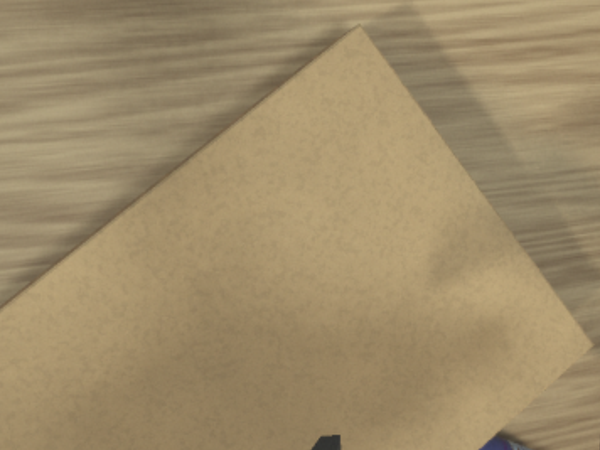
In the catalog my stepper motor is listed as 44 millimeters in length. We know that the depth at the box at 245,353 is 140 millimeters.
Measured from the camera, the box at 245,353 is 140 millimeters away.
